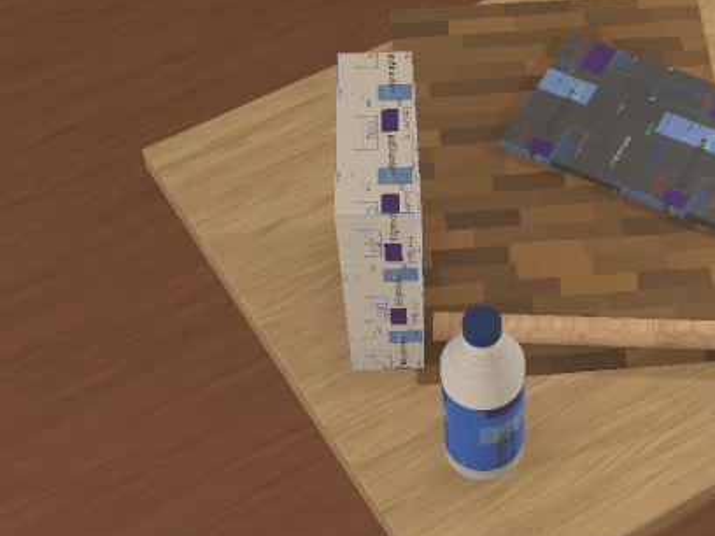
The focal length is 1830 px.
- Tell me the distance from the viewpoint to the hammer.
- 5.1 ft
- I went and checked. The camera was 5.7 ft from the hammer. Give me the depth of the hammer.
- 5.7 ft
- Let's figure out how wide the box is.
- 0.2 ft
